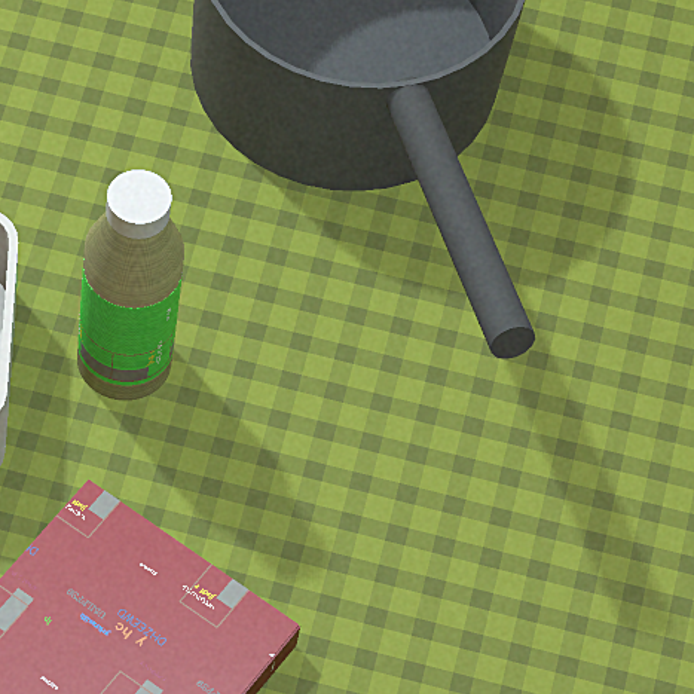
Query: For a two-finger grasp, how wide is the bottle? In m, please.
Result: 0.05m.
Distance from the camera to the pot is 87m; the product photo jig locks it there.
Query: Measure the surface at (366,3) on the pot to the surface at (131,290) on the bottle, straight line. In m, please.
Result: 0.3m.
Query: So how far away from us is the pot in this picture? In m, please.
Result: I think there's been a mix-up: it looks like 1.72m, not 87m.
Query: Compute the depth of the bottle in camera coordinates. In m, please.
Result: 1.52m.
